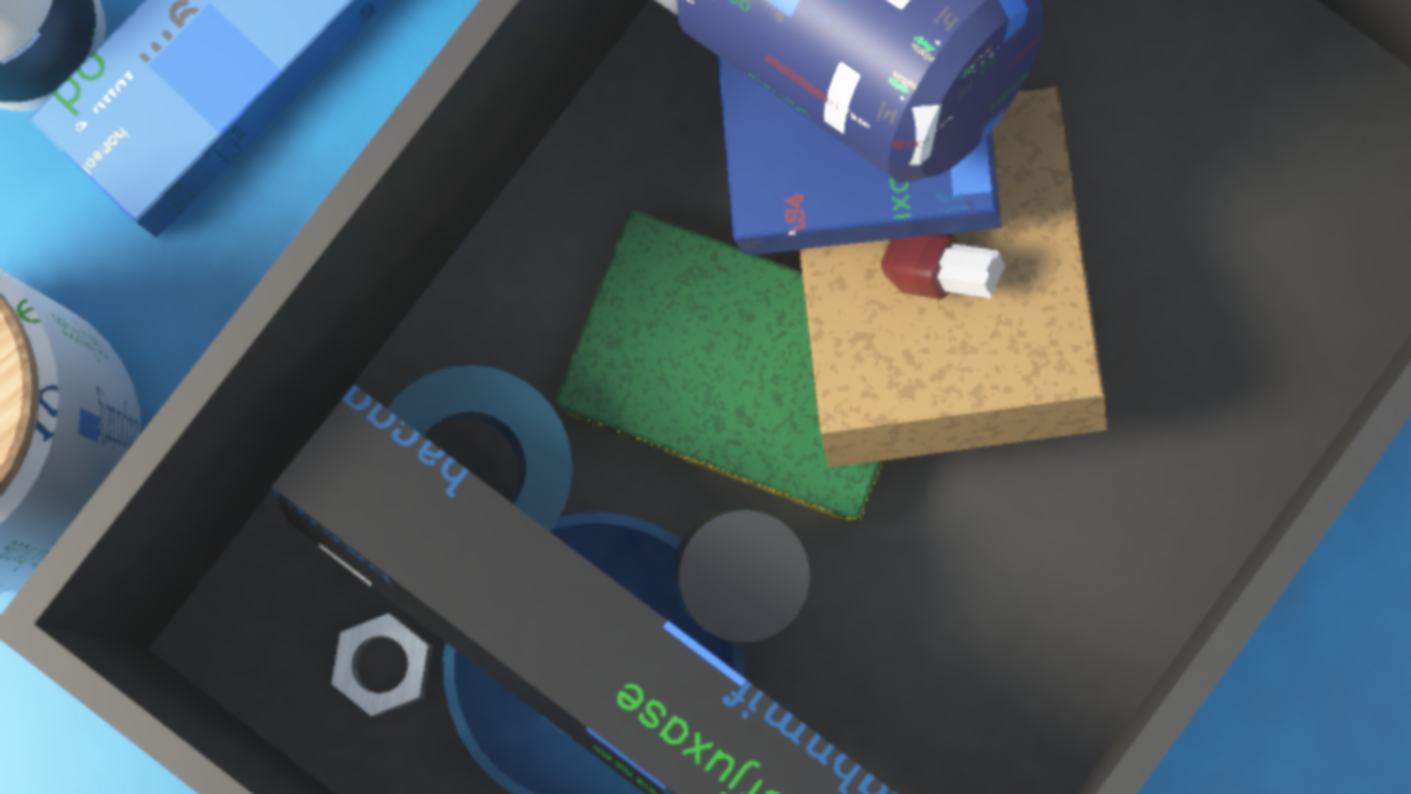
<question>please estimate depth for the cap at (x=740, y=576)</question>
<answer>Its depth is about 1.21 m.</answer>
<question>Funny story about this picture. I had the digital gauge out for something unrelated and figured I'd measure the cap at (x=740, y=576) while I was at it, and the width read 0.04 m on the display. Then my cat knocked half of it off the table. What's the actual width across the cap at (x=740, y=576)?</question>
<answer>0.04 m</answer>
